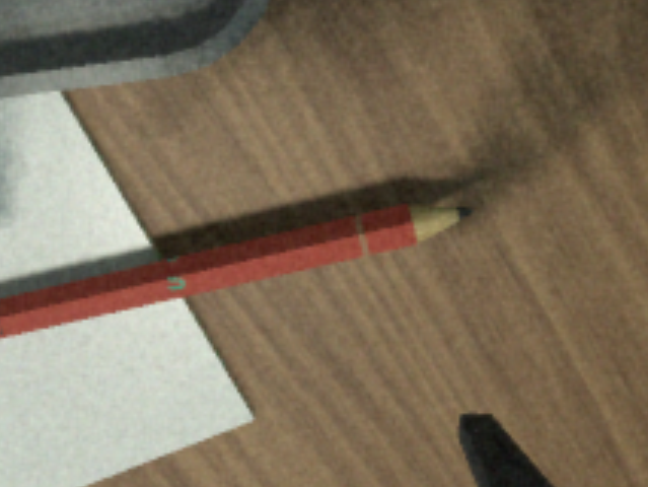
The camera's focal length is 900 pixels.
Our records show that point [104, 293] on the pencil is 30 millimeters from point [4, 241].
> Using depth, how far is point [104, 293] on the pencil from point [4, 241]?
30 millimeters
